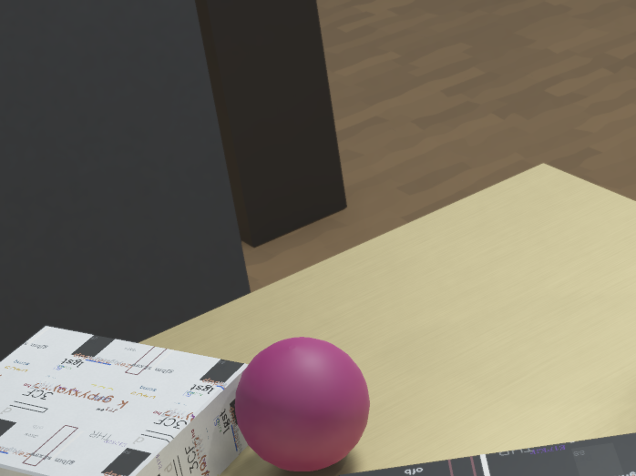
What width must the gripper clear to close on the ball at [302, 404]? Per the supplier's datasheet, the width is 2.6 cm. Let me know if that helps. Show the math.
True size ≈ 2.6 cm (your figure)
Answer: 2.6 cm
